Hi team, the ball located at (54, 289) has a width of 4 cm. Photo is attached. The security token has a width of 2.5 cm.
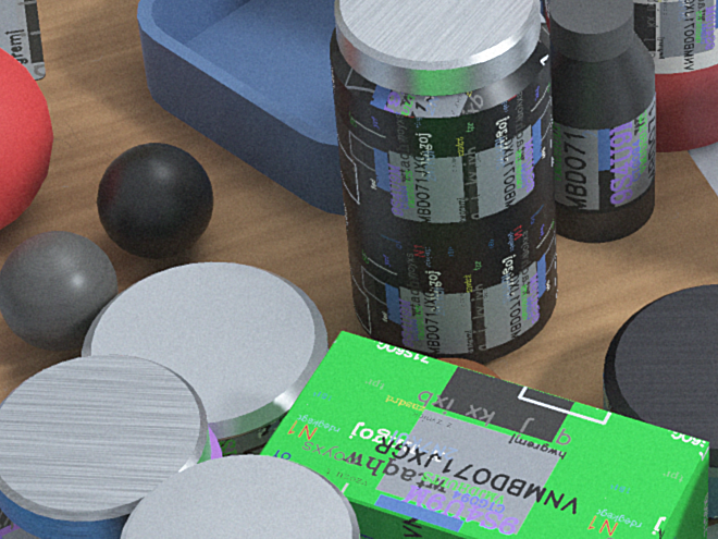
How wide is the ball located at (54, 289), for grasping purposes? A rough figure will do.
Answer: 4 cm
